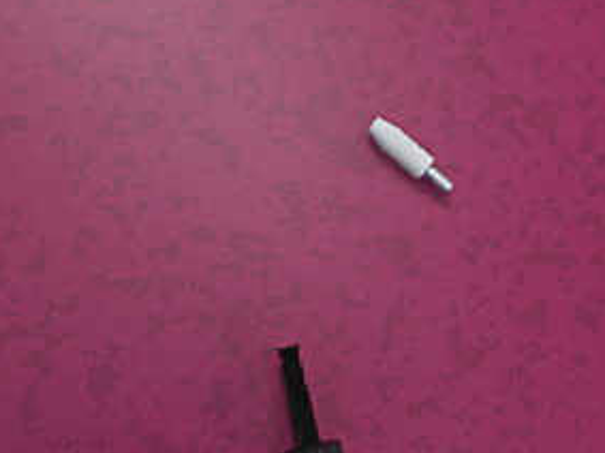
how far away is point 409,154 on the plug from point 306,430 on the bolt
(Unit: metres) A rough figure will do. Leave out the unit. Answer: 0.09
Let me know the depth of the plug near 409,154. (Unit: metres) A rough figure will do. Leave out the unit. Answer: 0.24
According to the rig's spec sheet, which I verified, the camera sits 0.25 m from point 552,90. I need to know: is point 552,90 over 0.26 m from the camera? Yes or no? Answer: No
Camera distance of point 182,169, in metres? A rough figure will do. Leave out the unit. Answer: 0.23
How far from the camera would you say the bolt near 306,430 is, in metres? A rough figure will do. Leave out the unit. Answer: 0.2
